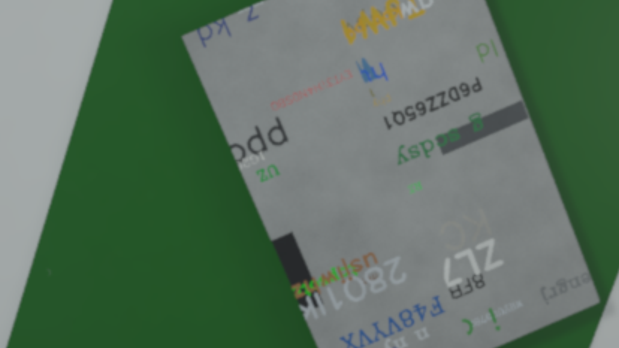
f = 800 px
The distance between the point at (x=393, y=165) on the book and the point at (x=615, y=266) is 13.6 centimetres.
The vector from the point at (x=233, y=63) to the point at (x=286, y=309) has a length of 13.1 centimetres.
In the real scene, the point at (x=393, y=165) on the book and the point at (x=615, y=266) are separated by 13.6 centimetres, point to point.
